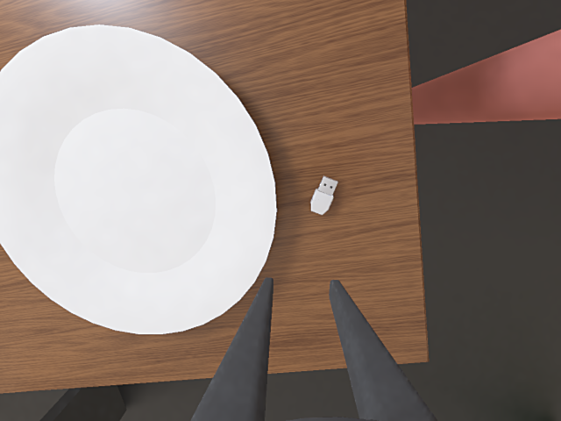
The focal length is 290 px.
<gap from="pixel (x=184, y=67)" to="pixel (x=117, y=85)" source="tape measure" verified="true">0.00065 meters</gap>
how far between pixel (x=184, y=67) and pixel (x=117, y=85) About 0.06 meters, going by the photo. Is 0.00065 meters a typo?
